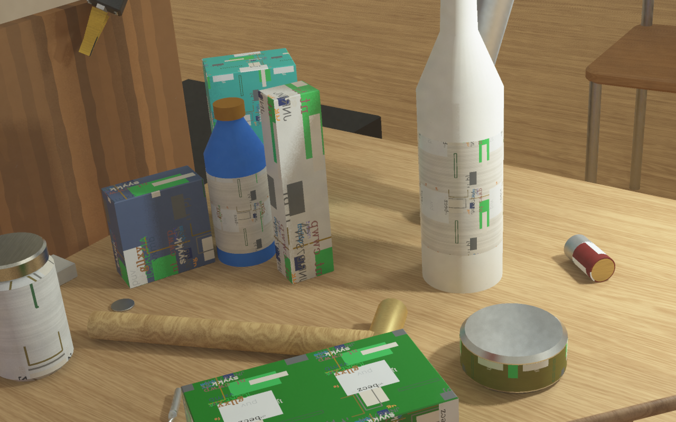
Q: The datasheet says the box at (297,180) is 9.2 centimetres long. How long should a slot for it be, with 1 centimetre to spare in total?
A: 10.2 centimetres
